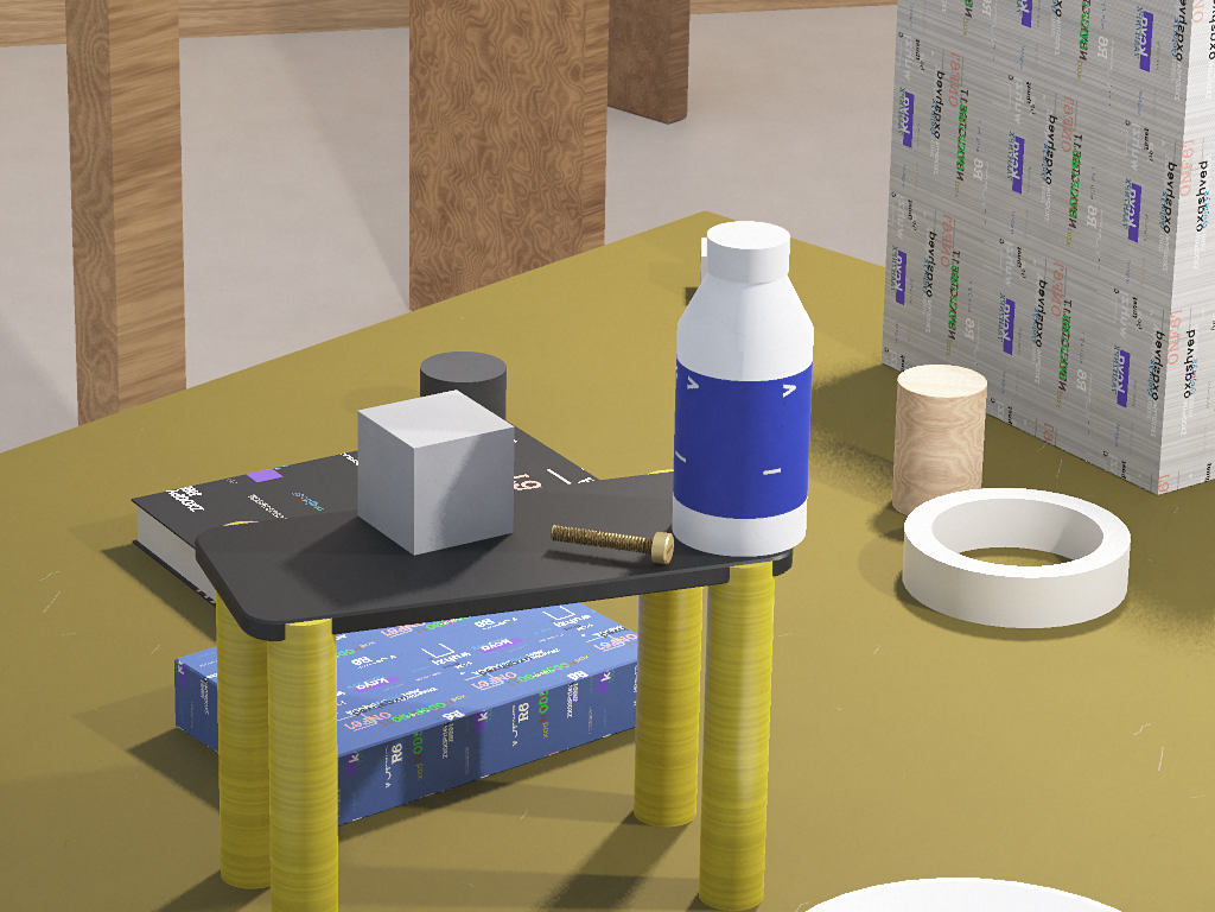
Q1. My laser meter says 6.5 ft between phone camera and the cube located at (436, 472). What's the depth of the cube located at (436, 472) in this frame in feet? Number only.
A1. 6.5

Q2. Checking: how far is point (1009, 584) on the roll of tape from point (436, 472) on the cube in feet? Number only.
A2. 1.6

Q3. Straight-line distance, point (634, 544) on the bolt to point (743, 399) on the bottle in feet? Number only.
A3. 0.3

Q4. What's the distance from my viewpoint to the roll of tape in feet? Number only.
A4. 7.7

